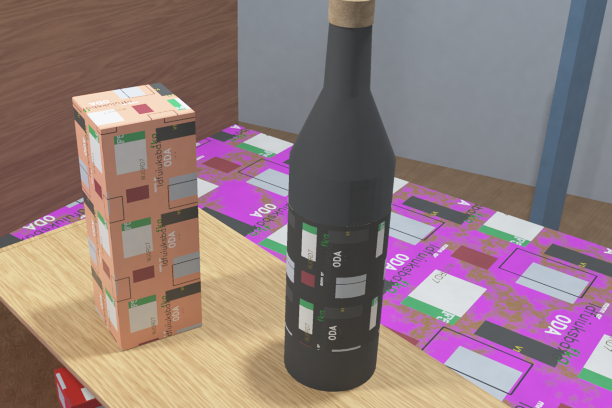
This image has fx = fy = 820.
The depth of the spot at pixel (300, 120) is 3844 mm.
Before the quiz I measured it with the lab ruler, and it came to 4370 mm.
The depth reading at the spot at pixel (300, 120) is 4370 mm.
